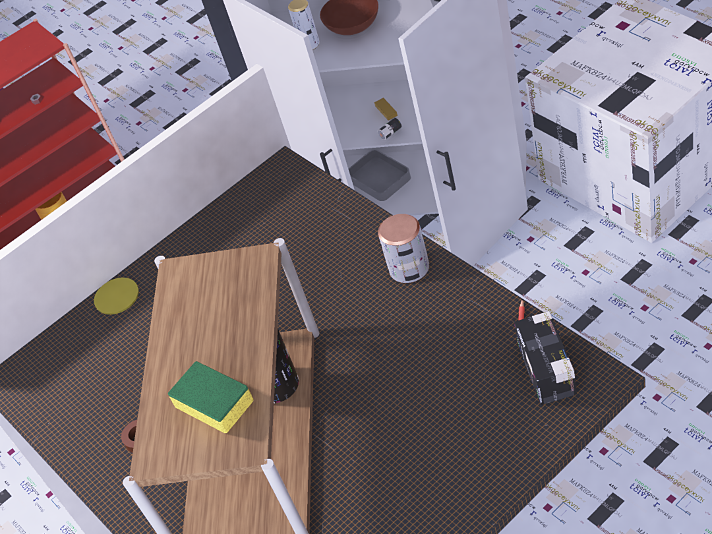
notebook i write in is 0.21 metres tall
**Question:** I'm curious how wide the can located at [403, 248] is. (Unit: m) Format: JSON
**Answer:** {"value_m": 0.07}

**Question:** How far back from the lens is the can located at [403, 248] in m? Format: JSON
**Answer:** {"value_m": 2.06}

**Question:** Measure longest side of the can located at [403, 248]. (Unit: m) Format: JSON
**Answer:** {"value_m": 0.12}

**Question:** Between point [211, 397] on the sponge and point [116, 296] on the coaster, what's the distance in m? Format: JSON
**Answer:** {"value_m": 0.63}

